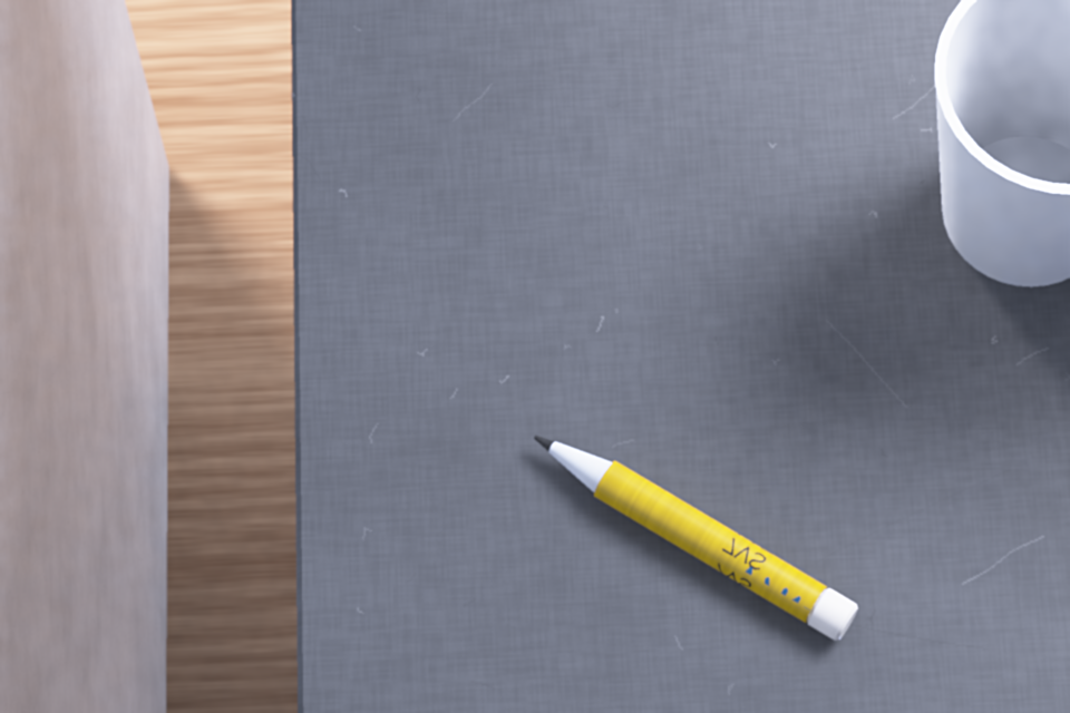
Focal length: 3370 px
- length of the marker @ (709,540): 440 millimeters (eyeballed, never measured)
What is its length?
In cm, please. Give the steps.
Distance from the camera ≈ 109.5 cm
Edge pixels: (534, 437), (849, 624)
Size in pixels = √((849 − 534)² + (624 − 437)²) = 366 px
Actual size = distance from the camera × size in pixels ÷ focal length = 109.5 × 366 ÷ 3370 = 11.9 cm
